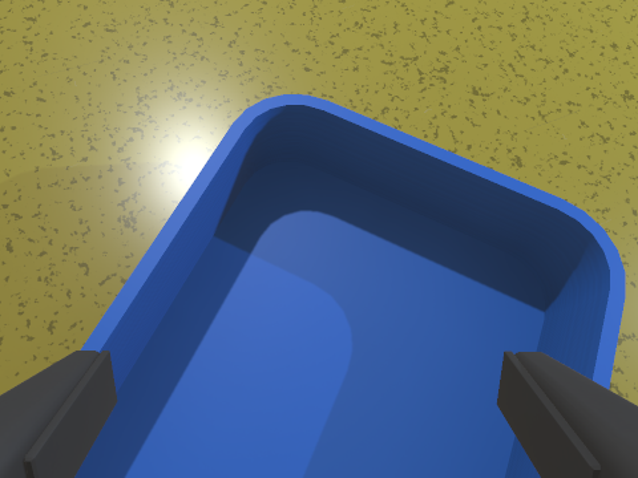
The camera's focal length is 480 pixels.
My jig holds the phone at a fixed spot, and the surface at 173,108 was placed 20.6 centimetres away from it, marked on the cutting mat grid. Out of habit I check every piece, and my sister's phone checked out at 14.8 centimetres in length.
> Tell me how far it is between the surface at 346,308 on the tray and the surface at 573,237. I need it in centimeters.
As the crow flies, the surface at 346,308 on the tray to the surface at 573,237 is 7.9cm.
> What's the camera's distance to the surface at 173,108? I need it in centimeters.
Relative to the camera, the surface at 173,108 sits at a depth of 20.6cm.
